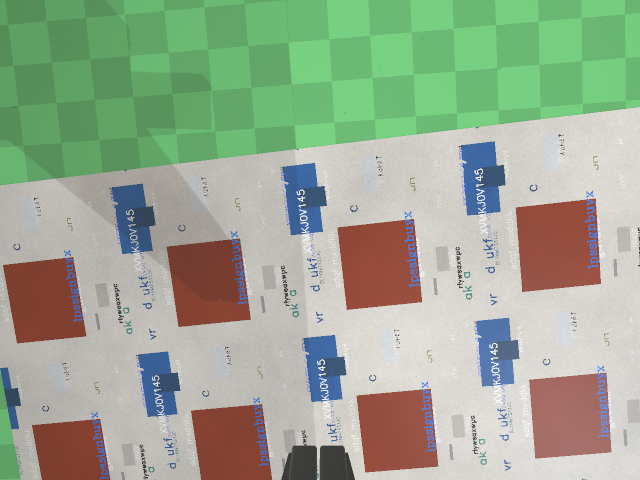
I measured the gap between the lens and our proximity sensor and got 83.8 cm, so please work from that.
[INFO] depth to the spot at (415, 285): 20.2 cm
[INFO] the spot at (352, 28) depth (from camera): 19.3 cm
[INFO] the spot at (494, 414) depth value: 20.6 cm
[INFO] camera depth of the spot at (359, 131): 19.7 cm
